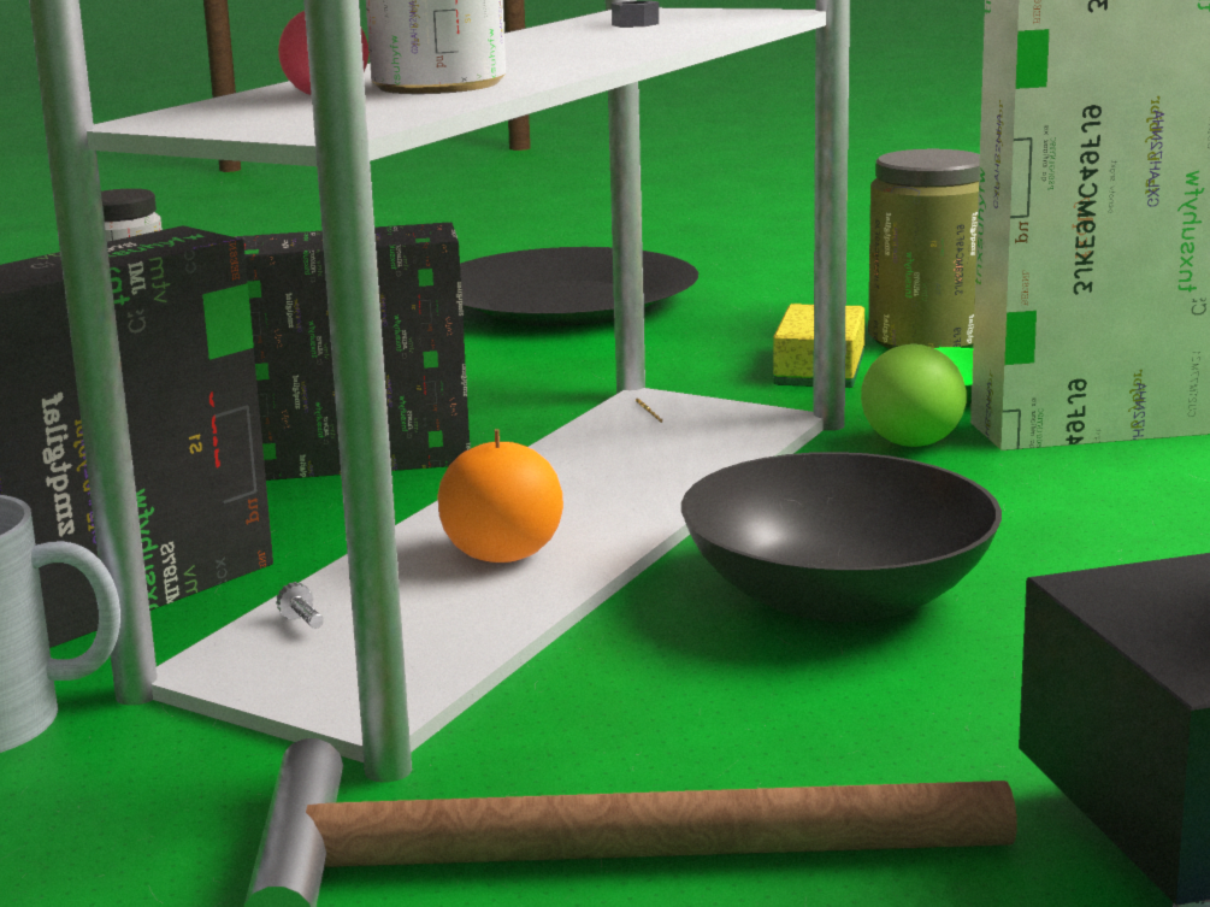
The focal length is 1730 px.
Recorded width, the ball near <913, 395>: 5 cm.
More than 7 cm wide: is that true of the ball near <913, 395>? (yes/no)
No.
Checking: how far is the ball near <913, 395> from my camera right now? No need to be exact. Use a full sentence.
The depth of the ball near <913, 395> is 84 cm.
